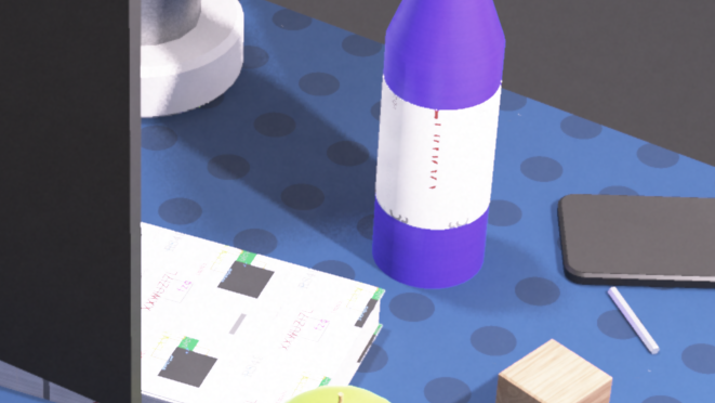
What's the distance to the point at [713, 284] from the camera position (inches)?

57

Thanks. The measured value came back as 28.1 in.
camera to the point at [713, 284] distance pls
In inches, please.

28.1

